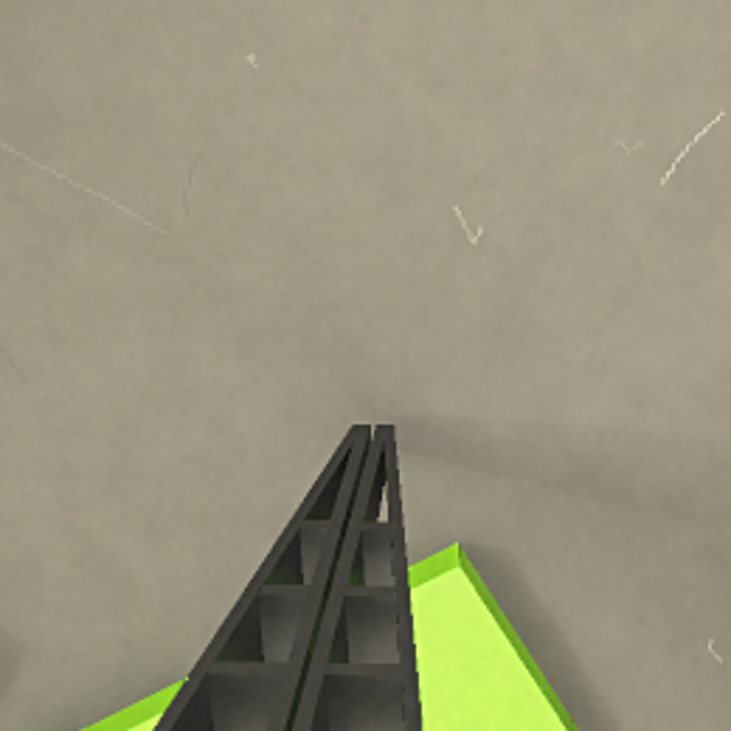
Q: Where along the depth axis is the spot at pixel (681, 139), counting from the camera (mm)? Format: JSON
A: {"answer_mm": 157}
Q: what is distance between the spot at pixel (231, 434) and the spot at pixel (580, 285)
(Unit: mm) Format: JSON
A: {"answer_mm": 53}
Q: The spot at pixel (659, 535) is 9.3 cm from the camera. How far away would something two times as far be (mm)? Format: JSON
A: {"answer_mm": 186}
